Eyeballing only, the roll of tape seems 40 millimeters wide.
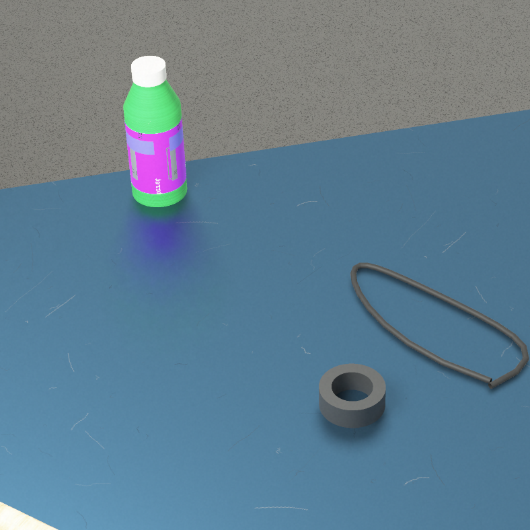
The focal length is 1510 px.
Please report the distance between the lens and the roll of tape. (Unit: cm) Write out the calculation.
Physical span ≈ 5.0 cm
Edge pixels: (319, 395), (385, 395)
Apparent span = 385 - 319 = 66 px
Distance from the camera = focal length · physical span / apparent span = 1510 · 5.0 / 66 = 114.4 cm
